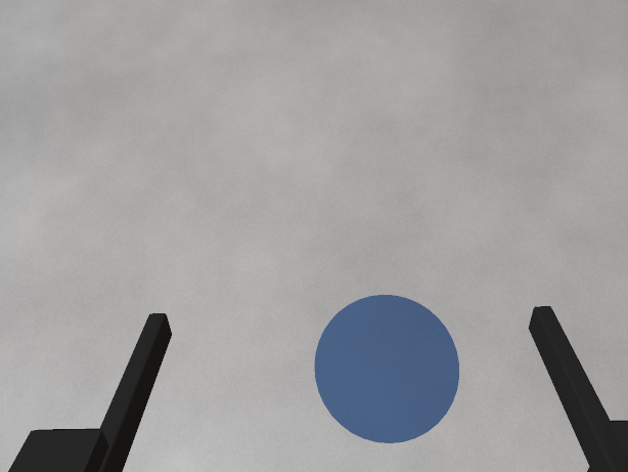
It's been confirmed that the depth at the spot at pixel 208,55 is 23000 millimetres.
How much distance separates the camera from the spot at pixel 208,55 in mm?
It looks closer to 226 millimetres, so I'd double-check that 23000 millimetres.
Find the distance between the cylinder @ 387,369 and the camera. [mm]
132 millimetres
